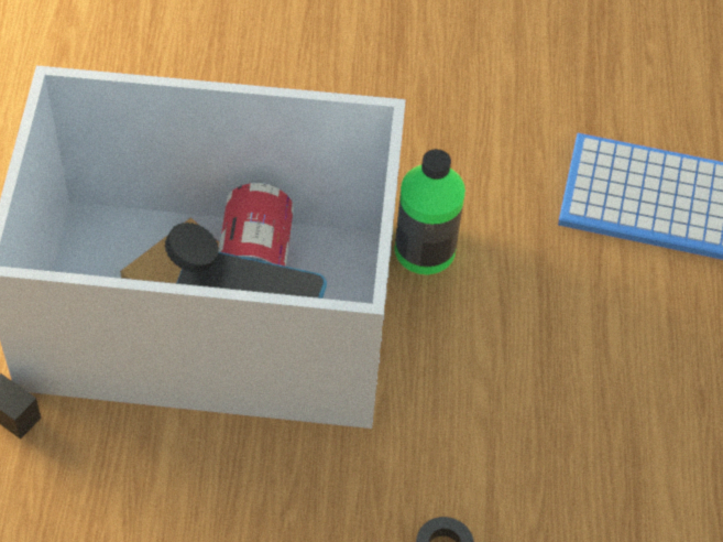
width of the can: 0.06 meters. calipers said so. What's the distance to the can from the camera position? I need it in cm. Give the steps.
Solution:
True size = 6.0 cm, as given
Edges: (225, 216), (291, 227)
Apparent size = √((291 - 225)² + (227 - 216)²) = 67 px
Focal length ≈ 1560 px
Depth = focal length × true size / apparent size = 1560 × 6.0 / 67 = 139.7 cm
